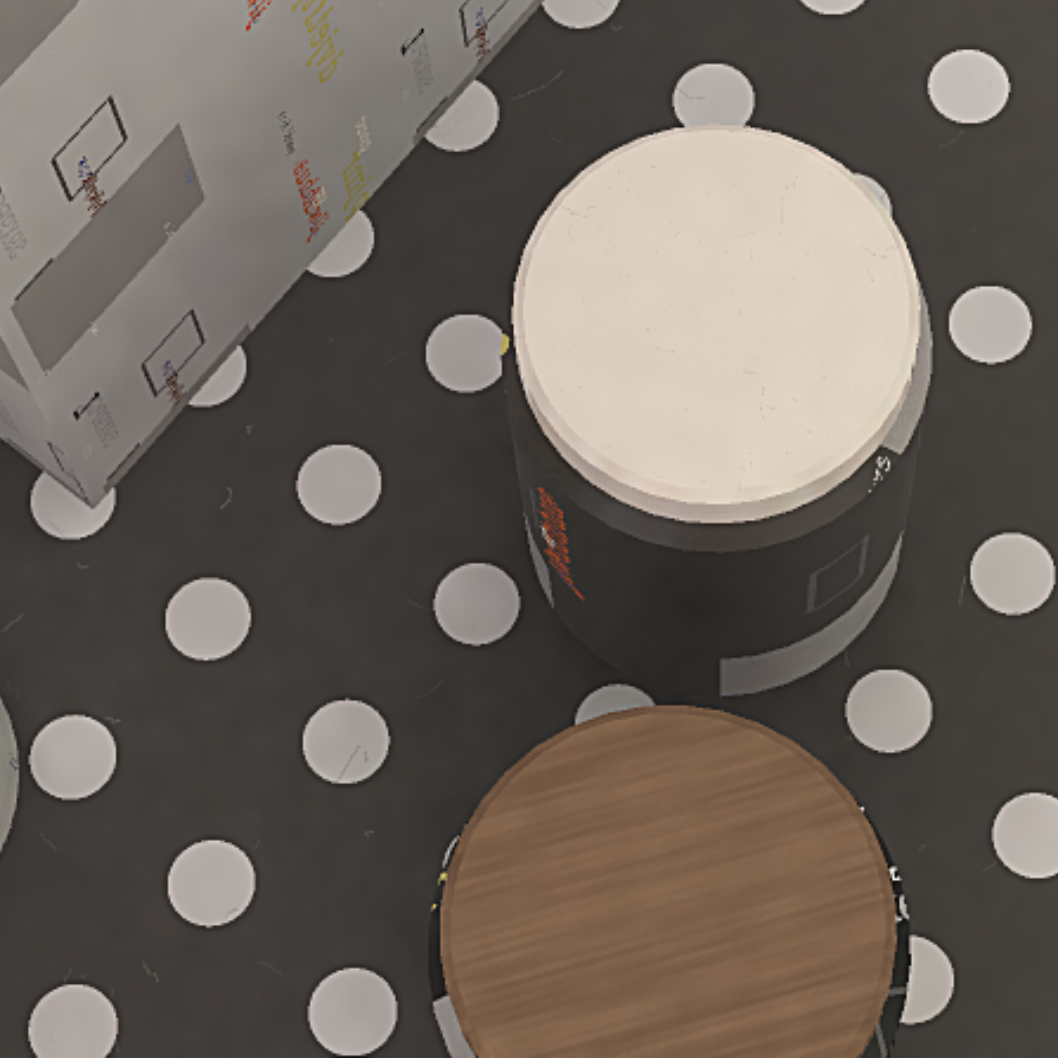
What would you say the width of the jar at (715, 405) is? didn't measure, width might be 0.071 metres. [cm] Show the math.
Distance ≈ 64.6 cm
Edges: (507, 410), (924, 410)
Apparent size = 924 − 507 = 417 px
Focal length ≈ 3500 px
Physical size = distance × apparent size / focal length = 64.6 × 417 / 3500 = 7.7 cm
